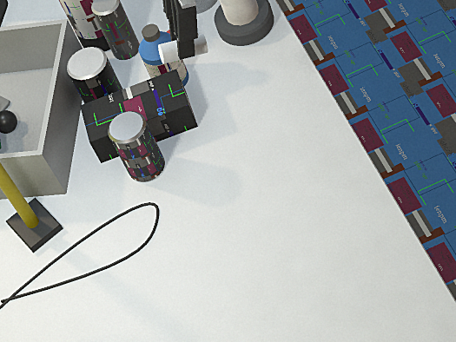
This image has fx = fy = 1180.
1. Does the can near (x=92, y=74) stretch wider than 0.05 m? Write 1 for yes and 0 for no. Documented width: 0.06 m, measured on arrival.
1
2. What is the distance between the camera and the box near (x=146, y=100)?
Depth: 1.71 m.
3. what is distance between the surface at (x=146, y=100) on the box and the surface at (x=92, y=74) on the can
0.09 m
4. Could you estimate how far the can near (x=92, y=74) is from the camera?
1.72 m from the camera.
